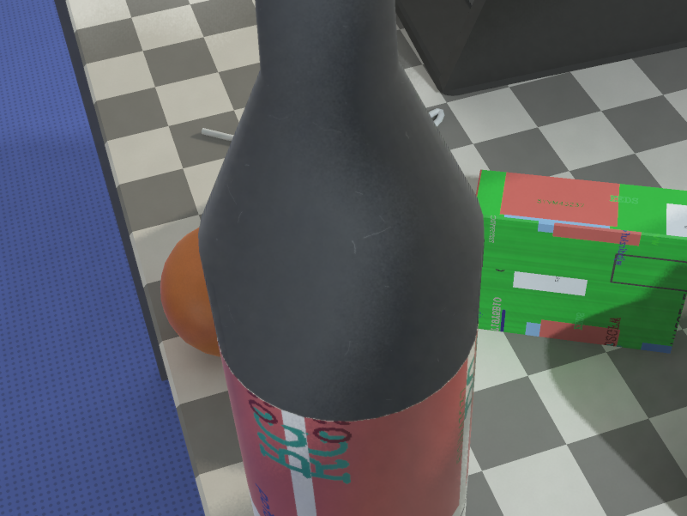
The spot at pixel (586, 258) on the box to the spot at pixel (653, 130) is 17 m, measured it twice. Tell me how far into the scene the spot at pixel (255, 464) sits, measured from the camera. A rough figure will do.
33 cm

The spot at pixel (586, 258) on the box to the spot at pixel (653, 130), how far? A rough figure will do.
It looks closer to 17 cm, so I'd double-check that 17 m.

